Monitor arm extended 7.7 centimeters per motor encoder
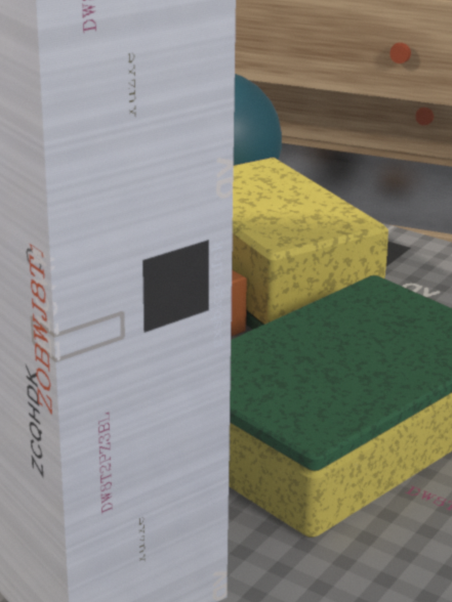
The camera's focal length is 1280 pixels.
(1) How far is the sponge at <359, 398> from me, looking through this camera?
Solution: 41.6 centimeters.
